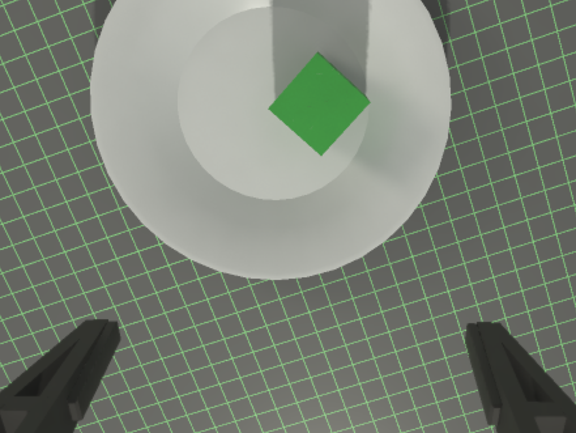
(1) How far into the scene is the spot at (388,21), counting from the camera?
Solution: Seen from the camera, the spot at (388,21) lies at a depth of 25.2 cm.
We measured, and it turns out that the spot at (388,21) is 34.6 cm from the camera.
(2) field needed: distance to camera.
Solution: The camera sees the spot at (388,21) at a depth of 34.6 cm.
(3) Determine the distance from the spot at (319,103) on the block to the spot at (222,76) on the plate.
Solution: Taking depth into account, the spot at (319,103) on the block and the spot at (222,76) on the plate are 7.5 cm apart.
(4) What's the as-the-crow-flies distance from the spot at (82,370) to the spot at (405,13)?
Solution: A straight line from the spot at (82,370) to the spot at (405,13) would be 27.1 cm long.
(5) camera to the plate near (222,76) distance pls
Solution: Measured from the camera, the plate near (222,76) is 37.4 cm away.
